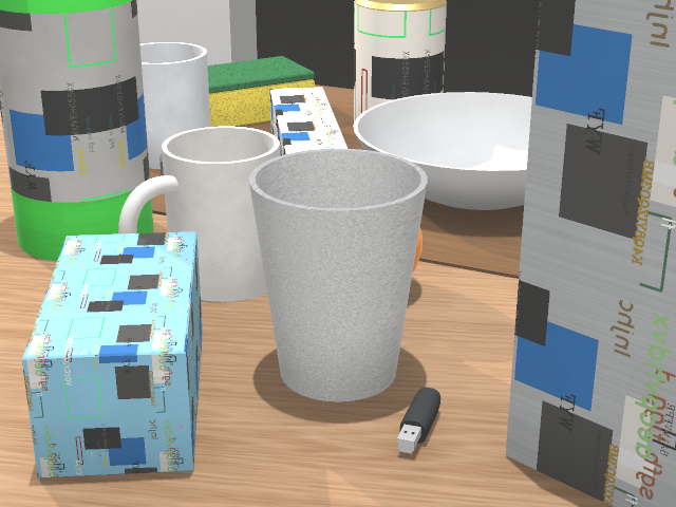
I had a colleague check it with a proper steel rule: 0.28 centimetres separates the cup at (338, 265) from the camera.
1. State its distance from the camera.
Roughly 50 centimetres. The 0.28 centimetres figure must have the wrong number or unit.
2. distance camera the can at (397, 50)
87 centimetres.
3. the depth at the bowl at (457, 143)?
85.1 centimetres.
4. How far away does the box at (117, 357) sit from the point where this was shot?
46.1 centimetres.
